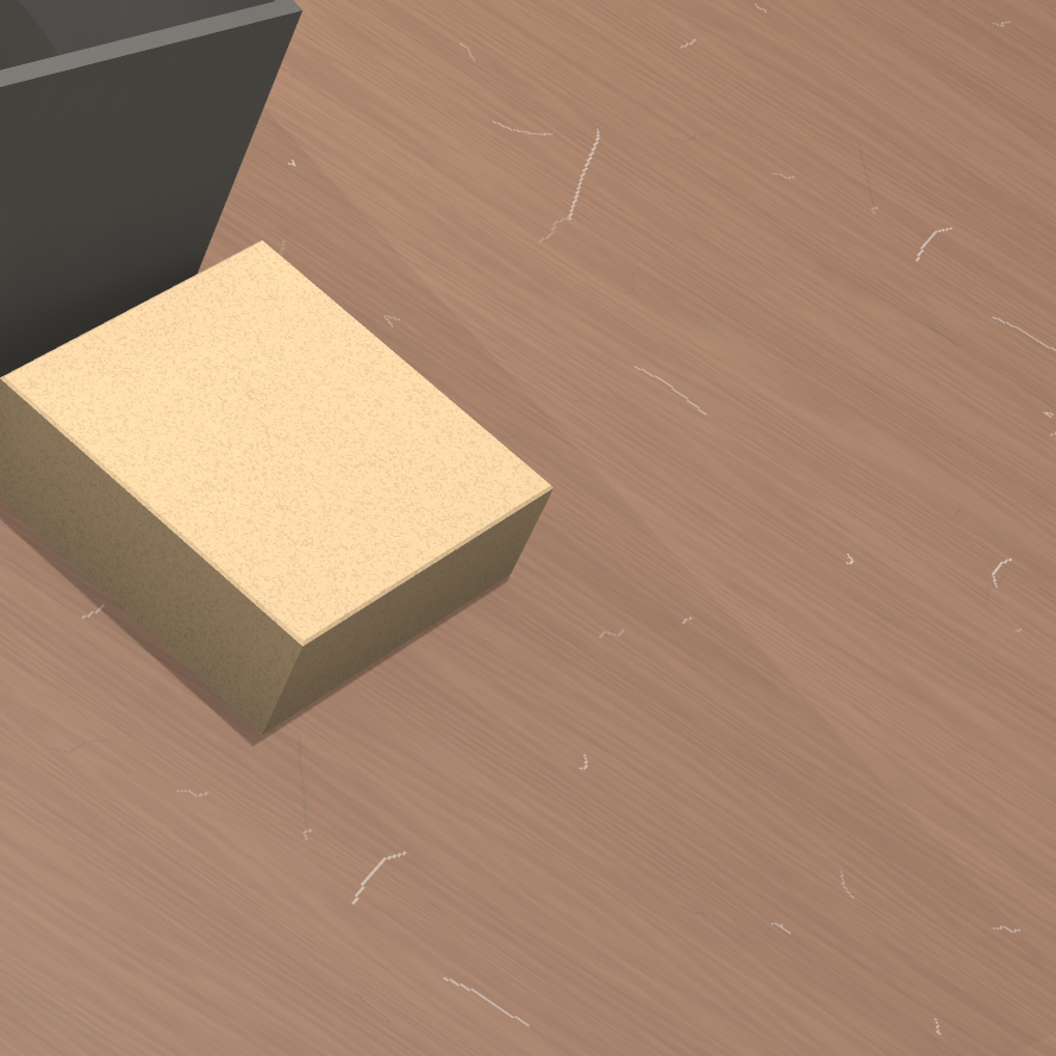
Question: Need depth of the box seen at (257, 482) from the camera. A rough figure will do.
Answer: ~112 cm

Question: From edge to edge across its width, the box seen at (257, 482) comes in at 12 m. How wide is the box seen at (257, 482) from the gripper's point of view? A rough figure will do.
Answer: Roughly 12 cm. The 12 m figure must have the wrong number or unit.

